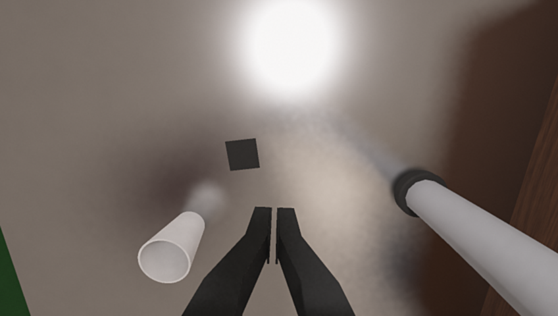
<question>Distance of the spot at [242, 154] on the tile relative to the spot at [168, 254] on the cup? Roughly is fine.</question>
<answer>Roughly 23 centimeters</answer>
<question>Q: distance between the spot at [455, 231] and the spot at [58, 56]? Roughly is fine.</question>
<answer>Roughly 66 centimeters</answer>
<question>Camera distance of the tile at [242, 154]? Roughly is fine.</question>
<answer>Roughly 42 centimeters</answer>
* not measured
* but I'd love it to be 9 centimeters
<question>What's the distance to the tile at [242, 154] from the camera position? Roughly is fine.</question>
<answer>Roughly 42 centimeters</answer>
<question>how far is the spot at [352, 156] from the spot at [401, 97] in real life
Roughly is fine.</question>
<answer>Roughly 13 centimeters</answer>
